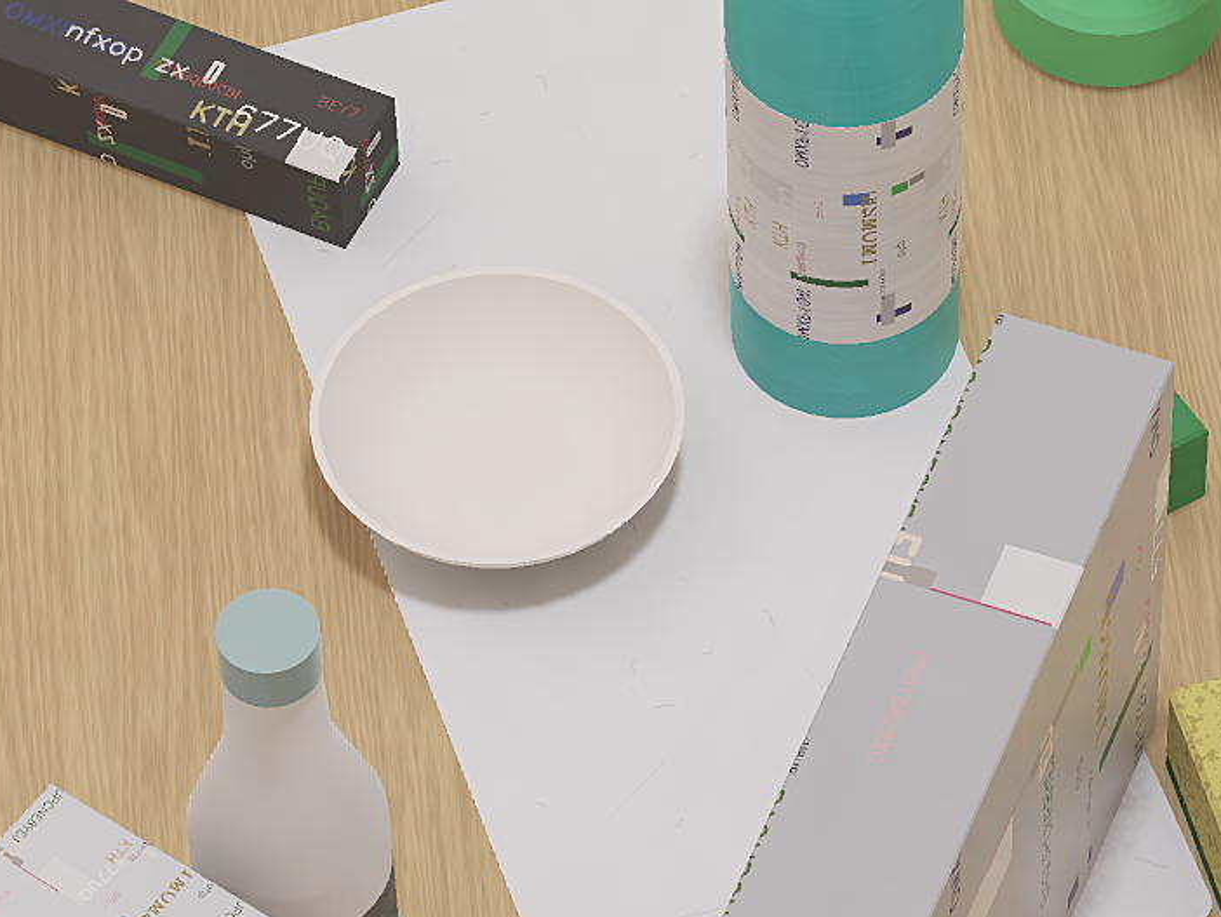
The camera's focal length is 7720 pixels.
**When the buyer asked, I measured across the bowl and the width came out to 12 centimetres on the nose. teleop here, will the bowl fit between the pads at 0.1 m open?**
nope

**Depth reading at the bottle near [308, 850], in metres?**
2.23 m

